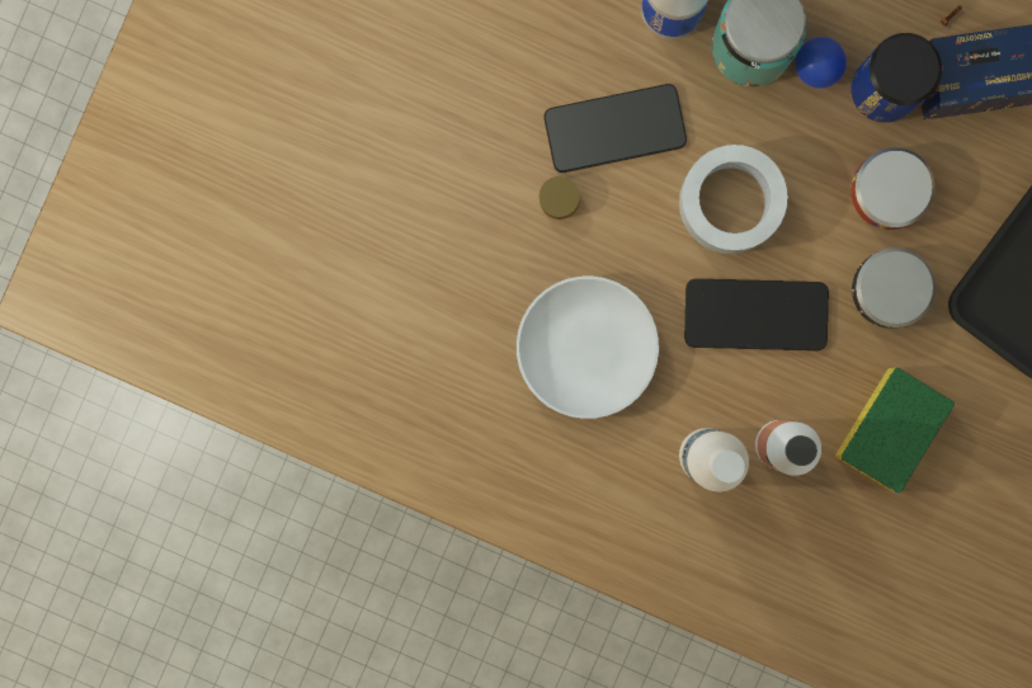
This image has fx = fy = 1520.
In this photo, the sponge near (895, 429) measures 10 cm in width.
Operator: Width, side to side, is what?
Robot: 10 cm
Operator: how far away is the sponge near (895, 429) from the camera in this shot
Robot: 202 cm
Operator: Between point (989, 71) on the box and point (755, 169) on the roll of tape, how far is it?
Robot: 32 cm
